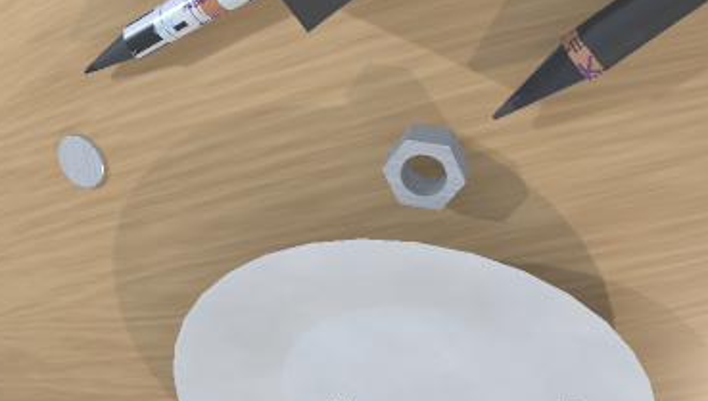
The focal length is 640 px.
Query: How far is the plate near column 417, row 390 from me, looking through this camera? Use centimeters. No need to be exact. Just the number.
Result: 29
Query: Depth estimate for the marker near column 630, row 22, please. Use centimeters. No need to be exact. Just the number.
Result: 17
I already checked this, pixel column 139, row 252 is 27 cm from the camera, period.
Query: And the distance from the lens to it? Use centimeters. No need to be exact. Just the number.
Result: 27
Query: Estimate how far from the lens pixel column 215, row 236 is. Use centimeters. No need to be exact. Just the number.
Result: 25
